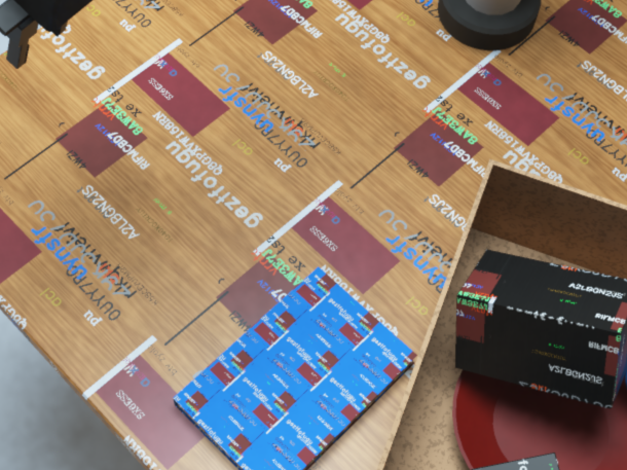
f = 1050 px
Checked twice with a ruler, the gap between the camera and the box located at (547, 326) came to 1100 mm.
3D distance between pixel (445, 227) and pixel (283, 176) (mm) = 220
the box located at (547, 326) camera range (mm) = 1100
